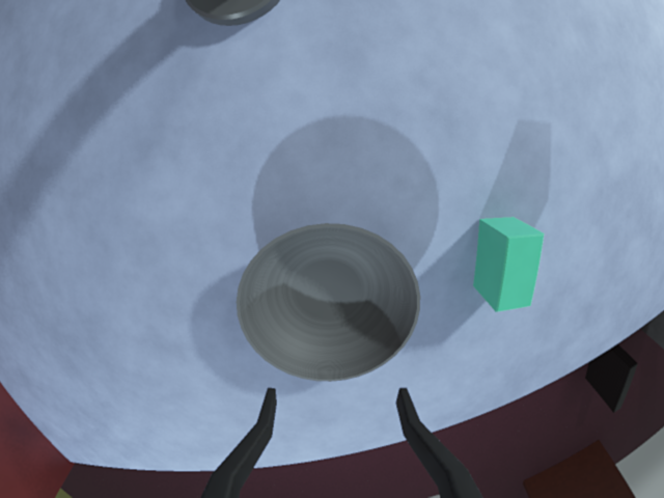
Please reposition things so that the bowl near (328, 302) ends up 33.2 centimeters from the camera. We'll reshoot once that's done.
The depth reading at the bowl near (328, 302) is 30.2 centimeters.
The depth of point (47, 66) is 20.4 centimeters.
